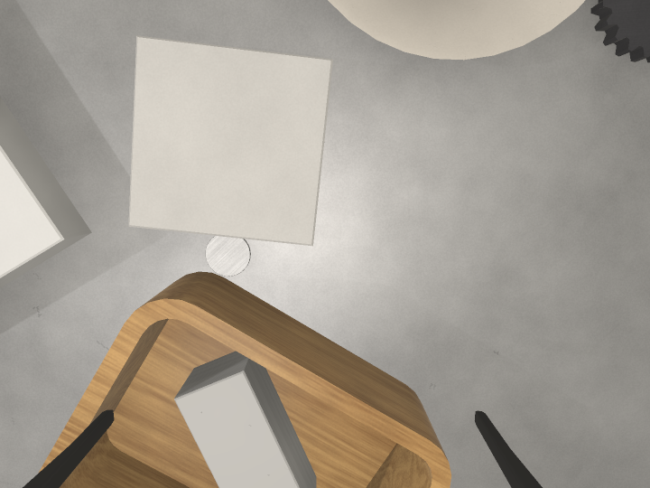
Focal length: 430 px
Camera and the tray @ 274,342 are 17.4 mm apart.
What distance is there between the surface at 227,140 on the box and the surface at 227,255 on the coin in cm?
5.7 cm
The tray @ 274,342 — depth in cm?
That 17.4 mm doesn't fit this picture. I'd estimate 17.4 cm.
